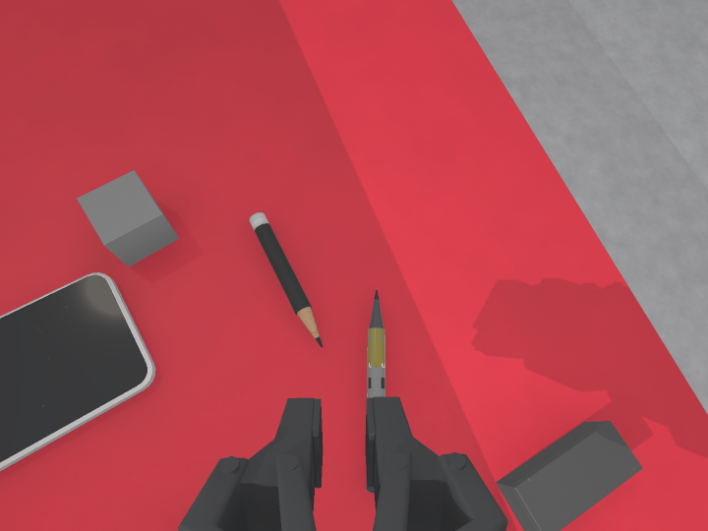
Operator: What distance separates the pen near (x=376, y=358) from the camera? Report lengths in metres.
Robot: 0.242 m.
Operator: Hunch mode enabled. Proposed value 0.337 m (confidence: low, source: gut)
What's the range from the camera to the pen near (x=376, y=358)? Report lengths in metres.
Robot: 0.242 m.
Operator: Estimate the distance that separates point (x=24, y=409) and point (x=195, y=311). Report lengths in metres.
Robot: 0.093 m.
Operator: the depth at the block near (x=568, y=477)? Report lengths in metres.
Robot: 0.215 m.
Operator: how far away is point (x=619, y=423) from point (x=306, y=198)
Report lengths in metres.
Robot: 0.23 m.
